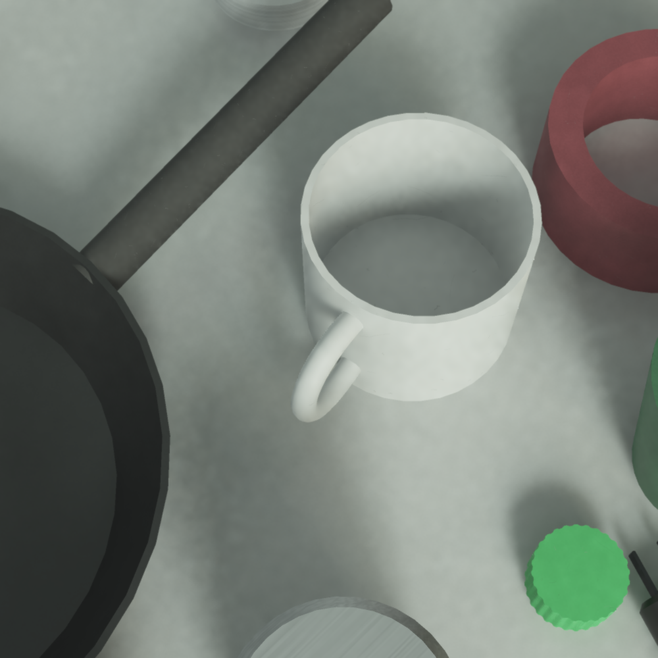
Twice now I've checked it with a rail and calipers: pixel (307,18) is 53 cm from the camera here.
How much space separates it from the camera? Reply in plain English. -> That's 53 cm.
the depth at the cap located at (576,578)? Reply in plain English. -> It's 42 cm away.
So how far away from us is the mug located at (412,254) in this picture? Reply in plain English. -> The depth is 48 cm.
